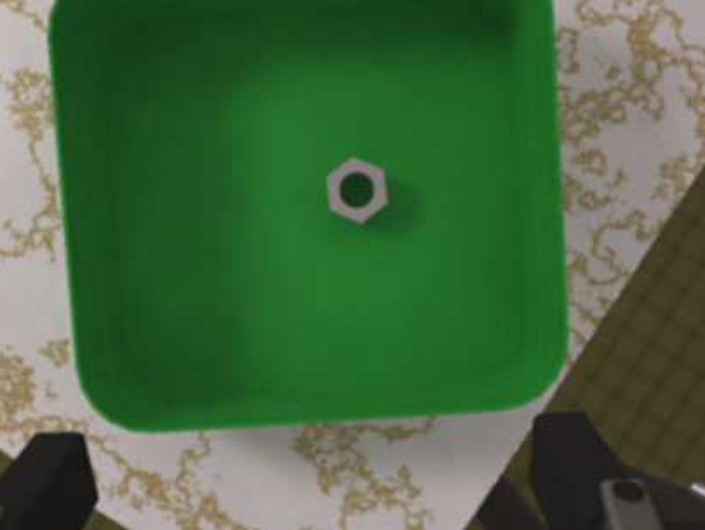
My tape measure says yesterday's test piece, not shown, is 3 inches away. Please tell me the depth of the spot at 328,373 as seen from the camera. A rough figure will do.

~15 inches

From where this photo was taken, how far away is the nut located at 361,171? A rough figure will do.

~14 inches

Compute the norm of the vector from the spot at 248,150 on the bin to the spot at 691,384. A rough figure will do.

~43 inches

